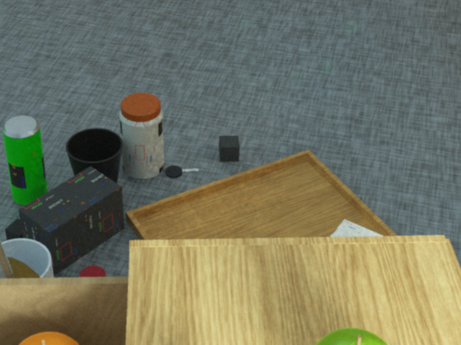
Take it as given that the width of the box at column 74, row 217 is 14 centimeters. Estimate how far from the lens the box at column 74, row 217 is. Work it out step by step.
True span ≈ 14.0 cm (given)
Opposite edges: (38, 241), (120, 186)
Span in pixels = √((120 − 38)² + (241 − 186)²) = 99 px
Focal length ≈ 880 px
Depth = focal length × true span ÷ span in pixels = 880 × 14.0 ÷ 99 = 124.4 cm
